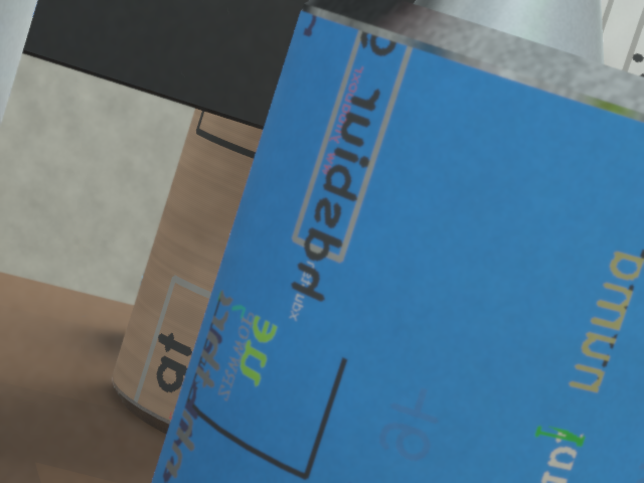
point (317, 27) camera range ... 21.7 cm
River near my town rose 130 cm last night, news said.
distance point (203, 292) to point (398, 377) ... 24.7 cm
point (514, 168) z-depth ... 20 cm
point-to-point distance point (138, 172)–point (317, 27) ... 359.1 cm
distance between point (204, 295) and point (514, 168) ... 25.4 cm
